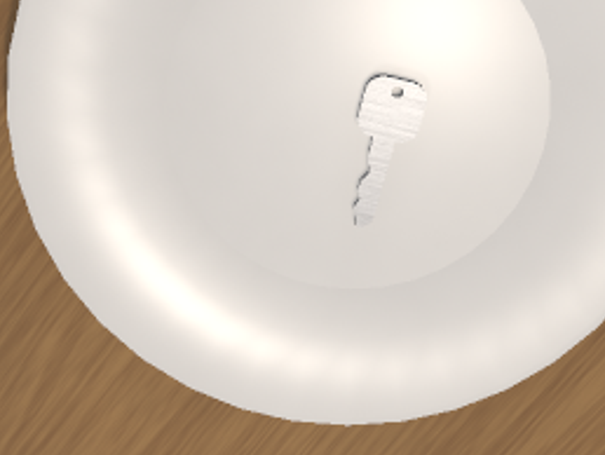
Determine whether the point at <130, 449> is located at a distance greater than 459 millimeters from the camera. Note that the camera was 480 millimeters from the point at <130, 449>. Yes.
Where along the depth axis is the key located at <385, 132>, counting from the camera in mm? Roughly 419 millimeters.
